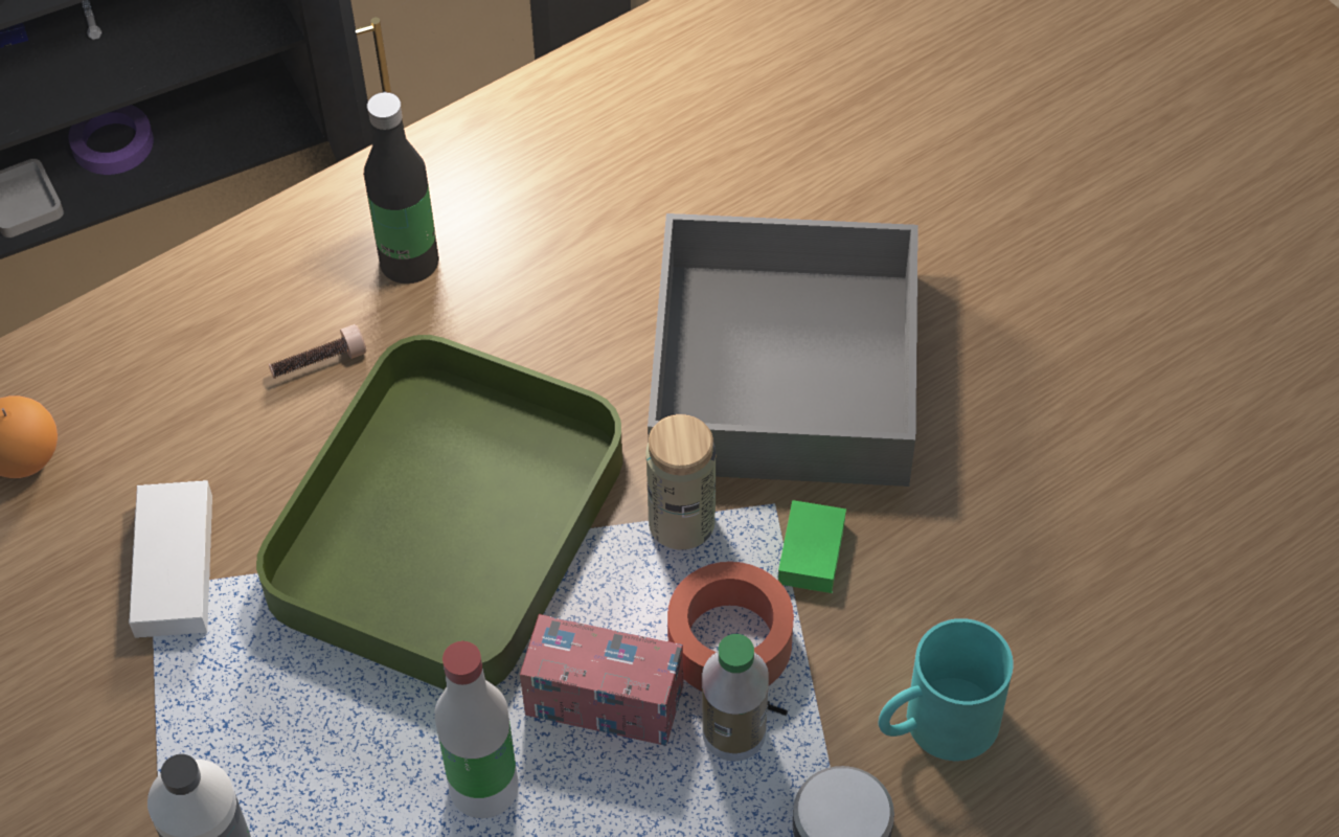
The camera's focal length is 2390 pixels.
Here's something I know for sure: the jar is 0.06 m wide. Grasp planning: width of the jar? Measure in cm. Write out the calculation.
Physical size = 6.0 cm (given)
No estimate is needed, so the answer is 6.0 cm.
